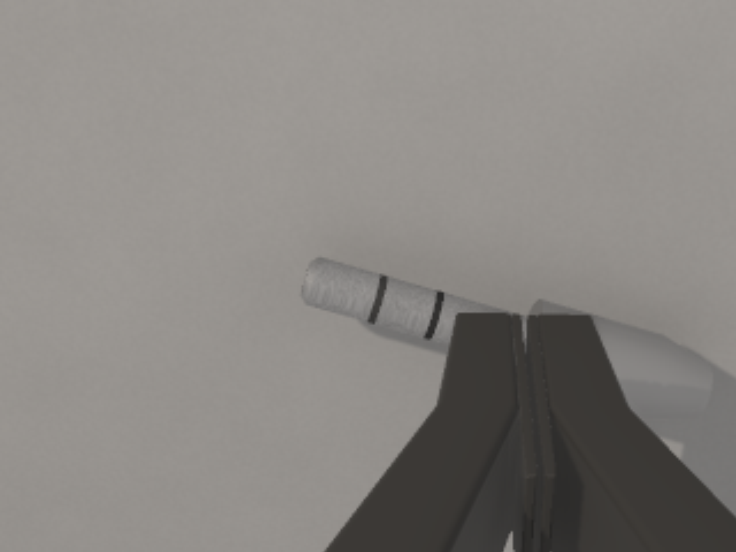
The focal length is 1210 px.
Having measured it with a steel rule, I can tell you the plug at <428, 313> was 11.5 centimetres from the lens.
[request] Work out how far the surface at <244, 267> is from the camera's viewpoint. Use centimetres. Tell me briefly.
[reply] Depth: 12.1 centimetres.
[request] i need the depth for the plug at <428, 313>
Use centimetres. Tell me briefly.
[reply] That's given as 11.5 centimetres.
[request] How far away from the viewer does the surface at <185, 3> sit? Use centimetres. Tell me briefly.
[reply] The depth is 11 centimetres.
